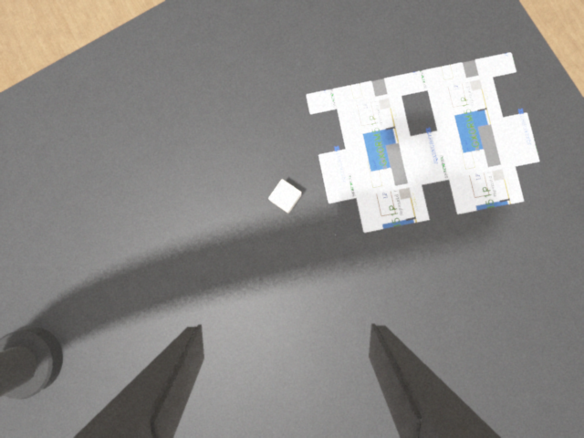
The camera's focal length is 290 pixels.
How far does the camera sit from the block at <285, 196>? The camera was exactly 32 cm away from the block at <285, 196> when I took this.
32 cm

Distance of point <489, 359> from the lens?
around 32.8 cm

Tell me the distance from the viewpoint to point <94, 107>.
around 36 cm

